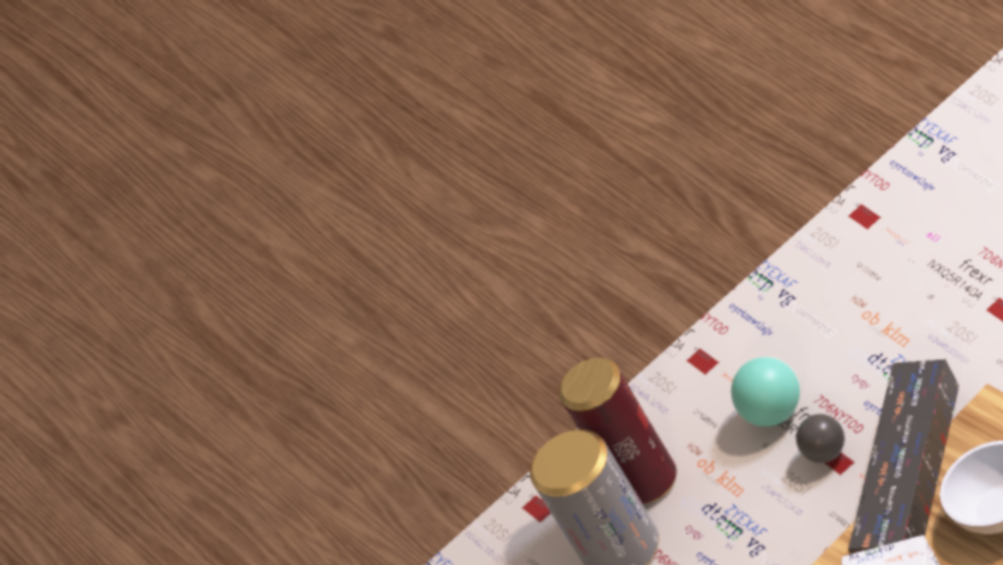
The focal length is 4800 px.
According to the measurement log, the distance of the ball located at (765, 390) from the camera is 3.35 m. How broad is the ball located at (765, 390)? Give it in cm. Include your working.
Depth: about 335.0 cm (your figure)
Edge pixels: (731, 391), (799, 391)
Size in pixels = 799 - 731 = 68 px
Real size = depth * size in pixels / focal length = 335.0 * 68 / 4800 = 4.7 cm
